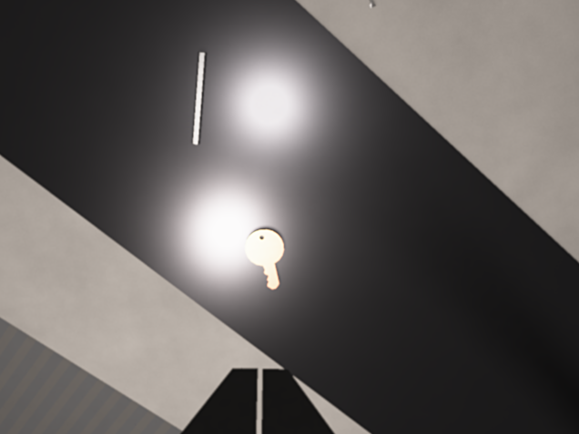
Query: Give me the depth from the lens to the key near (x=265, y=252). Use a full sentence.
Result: The range from the camera to the key near (x=265, y=252) is 0.385 meters.
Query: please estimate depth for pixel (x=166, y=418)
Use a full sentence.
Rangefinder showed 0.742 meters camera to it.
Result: In camera coordinates, pixel (x=166, y=418) has a depth of 0.742 meters.
